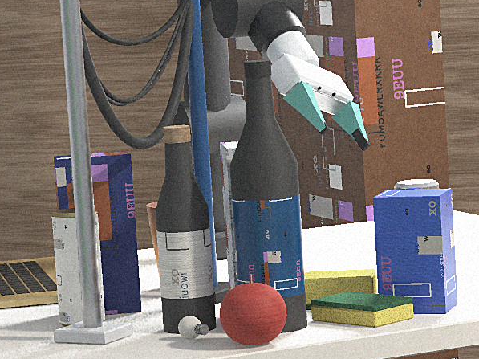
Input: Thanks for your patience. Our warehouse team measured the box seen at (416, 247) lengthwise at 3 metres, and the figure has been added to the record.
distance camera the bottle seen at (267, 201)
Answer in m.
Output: 2.85 metres.
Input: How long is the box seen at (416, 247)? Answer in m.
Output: That 3 metres doesn't fit this picture. I'd estimate 0.14 metres.
